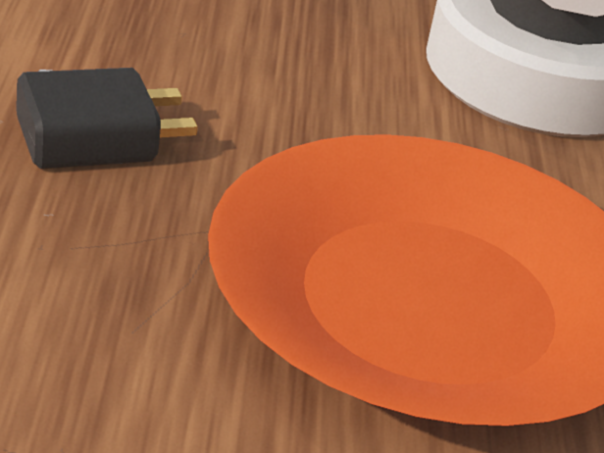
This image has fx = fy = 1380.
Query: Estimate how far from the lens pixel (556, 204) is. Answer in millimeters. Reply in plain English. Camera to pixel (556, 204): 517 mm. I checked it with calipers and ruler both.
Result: The distance between the lens and pixel (556, 204) is 517 mm.
